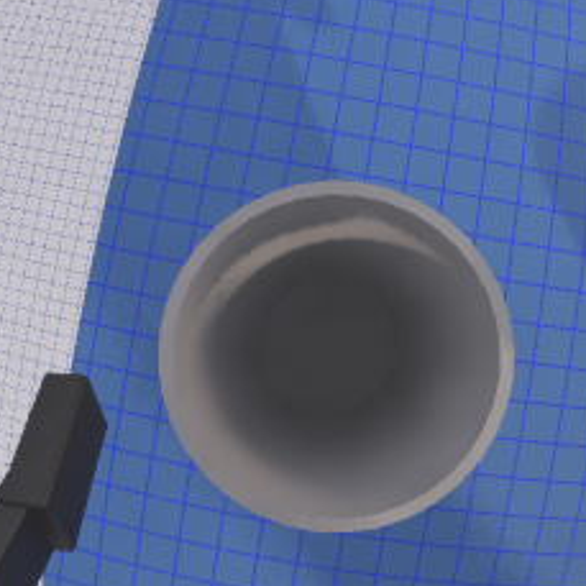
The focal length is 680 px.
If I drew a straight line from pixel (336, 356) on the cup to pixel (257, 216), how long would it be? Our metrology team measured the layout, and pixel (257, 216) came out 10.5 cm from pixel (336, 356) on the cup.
10.5 cm
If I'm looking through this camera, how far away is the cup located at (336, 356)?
approx. 23.7 cm
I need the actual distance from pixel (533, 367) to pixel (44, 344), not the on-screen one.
approx. 104.9 cm
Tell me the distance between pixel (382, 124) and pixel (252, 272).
approx. 9.7 cm
